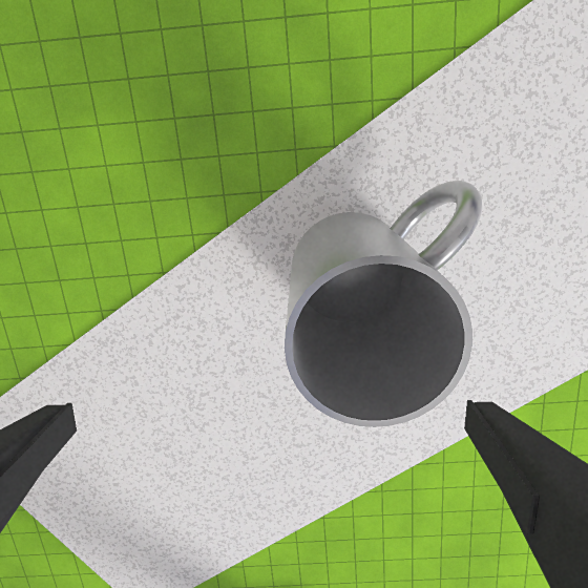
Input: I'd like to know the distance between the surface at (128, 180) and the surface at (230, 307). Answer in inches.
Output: 3.8
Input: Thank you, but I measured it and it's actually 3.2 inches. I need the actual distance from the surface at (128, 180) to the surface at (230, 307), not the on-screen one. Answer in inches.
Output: 3.2
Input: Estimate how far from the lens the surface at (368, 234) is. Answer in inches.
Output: 6.5
